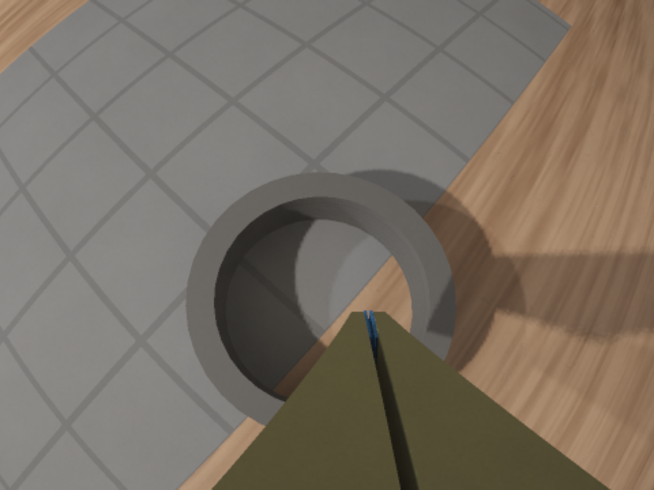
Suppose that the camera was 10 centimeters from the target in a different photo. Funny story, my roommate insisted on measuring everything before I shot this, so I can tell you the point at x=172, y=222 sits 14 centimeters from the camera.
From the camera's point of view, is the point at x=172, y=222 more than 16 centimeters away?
No

